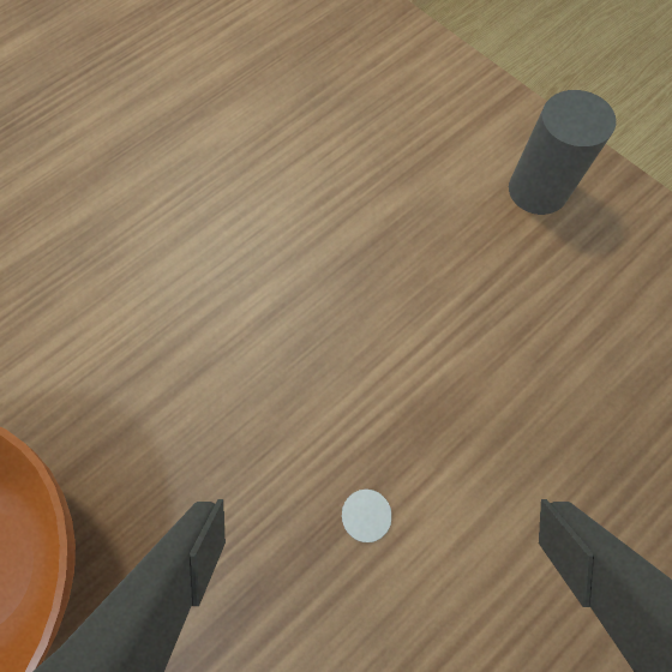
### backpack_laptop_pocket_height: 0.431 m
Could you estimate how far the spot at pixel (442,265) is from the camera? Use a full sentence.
The spot at pixel (442,265) has a depth from the camera of 0.277 m.

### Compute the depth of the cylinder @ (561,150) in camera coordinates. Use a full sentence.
The depth of the cylinder @ (561,150) is 0.238 m.

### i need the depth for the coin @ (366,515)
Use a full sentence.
The range from the camera to the coin @ (366,515) is 0.232 m.

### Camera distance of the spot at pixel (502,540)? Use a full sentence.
Measured from the camera, the spot at pixel (502,540) is 0.228 m away.

